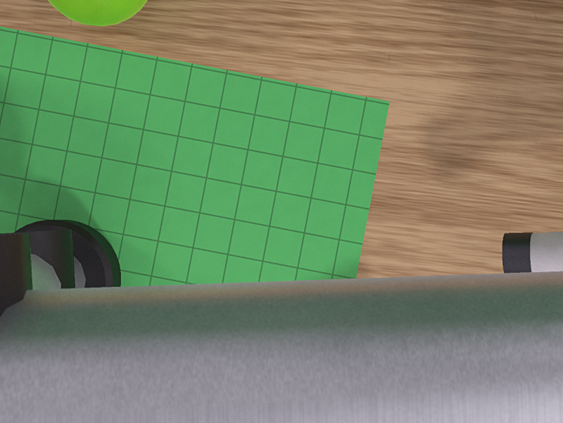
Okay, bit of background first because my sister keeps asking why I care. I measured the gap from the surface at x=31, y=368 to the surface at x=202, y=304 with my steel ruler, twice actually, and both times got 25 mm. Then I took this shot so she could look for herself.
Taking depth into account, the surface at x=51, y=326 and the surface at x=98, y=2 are 290 mm apart.
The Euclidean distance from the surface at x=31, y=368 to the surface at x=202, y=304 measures 25 mm.
